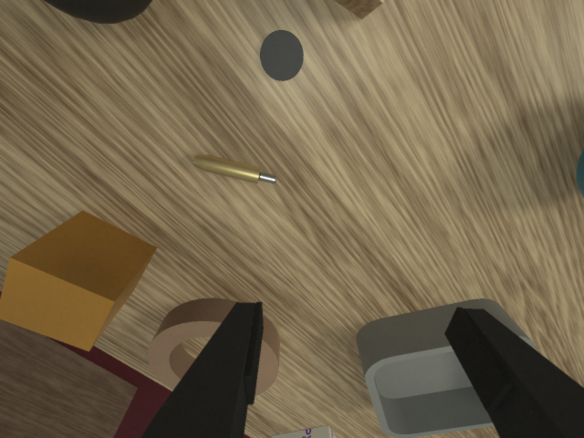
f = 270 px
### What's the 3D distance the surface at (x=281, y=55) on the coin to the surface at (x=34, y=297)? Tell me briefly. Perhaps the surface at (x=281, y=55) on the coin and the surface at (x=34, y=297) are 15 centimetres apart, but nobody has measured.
Approximately 19 centimetres.

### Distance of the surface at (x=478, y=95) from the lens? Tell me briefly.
15 centimetres.

